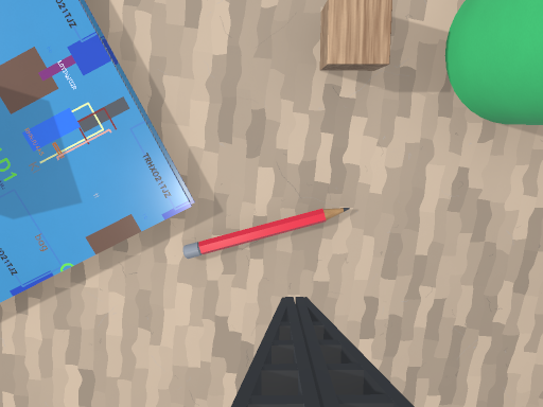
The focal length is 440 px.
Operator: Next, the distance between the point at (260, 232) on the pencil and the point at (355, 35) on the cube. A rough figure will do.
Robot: Straight line: 12 centimeters.
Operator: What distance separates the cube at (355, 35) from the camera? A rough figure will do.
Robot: 21 centimeters.
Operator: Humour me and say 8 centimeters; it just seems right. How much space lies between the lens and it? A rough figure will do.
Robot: It's 21 centimeters away.
